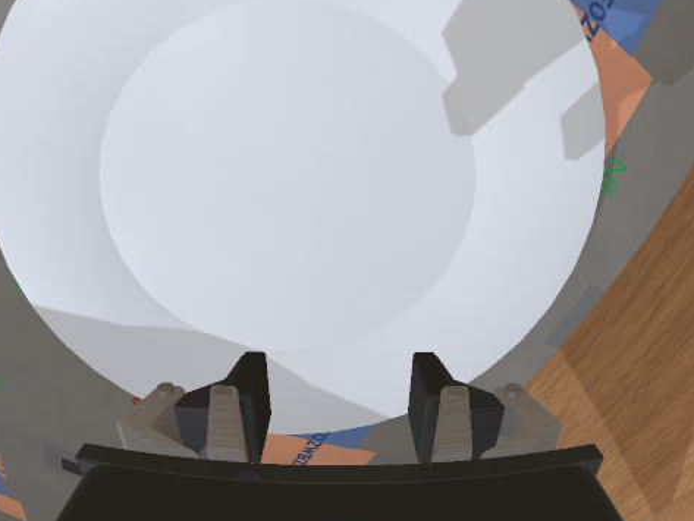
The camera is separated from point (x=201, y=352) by 19.8 centimeters.
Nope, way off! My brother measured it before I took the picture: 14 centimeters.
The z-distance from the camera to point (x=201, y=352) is 14 centimeters.
